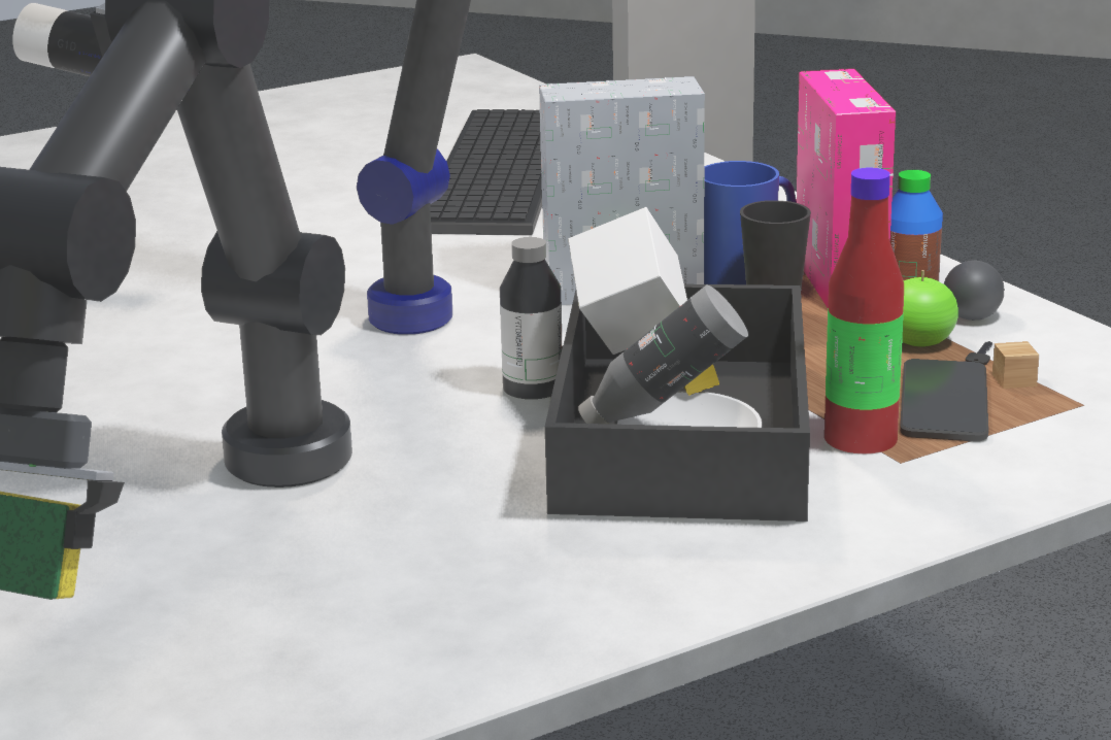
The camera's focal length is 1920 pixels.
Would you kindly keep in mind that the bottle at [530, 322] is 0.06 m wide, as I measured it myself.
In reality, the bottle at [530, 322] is 0.06 m wide.
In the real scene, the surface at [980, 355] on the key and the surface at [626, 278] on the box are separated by 0.42 m, point to point.
